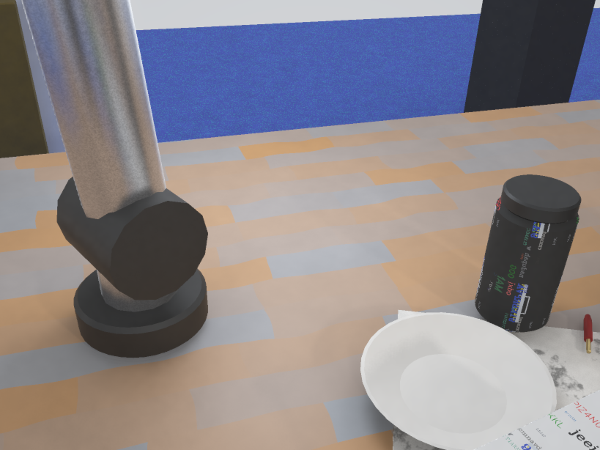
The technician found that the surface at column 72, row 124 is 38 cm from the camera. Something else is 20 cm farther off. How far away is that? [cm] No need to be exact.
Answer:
58 cm
